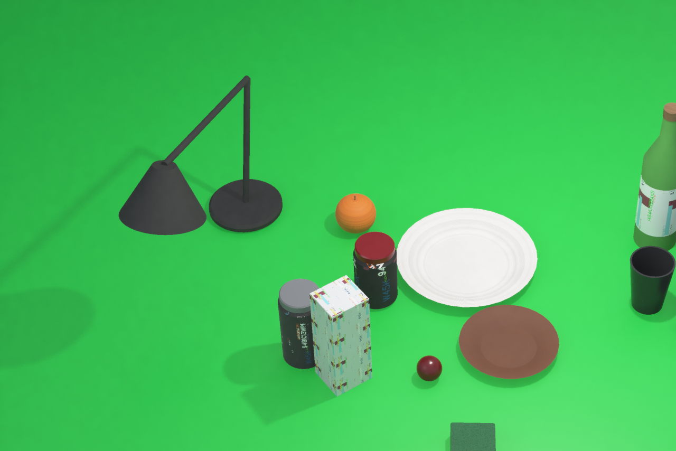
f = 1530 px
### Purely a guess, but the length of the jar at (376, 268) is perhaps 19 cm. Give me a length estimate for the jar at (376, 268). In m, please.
0.14

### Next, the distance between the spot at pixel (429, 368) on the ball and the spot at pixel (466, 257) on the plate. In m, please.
0.3

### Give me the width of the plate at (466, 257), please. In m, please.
0.25

